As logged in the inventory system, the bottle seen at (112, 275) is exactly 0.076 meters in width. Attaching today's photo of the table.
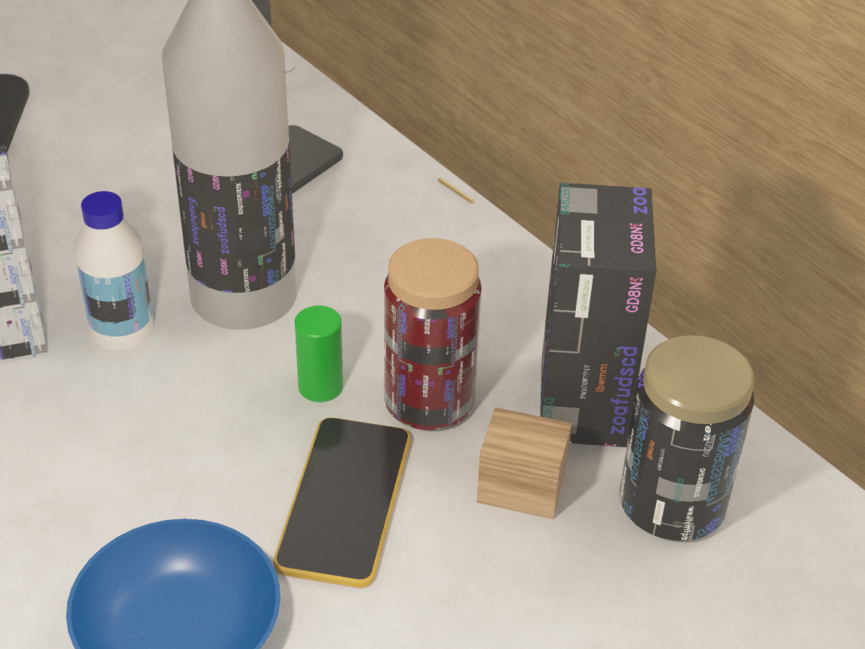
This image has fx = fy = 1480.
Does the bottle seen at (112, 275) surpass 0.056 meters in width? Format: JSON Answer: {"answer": true}
